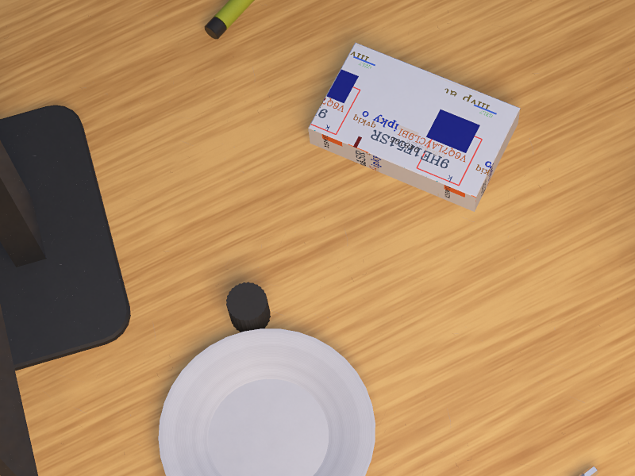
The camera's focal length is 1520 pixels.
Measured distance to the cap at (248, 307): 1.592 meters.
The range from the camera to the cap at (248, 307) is 1.592 meters.
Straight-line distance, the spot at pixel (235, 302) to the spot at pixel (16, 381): 0.26 meters.
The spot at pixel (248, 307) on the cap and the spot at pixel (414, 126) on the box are 0.276 meters apart.
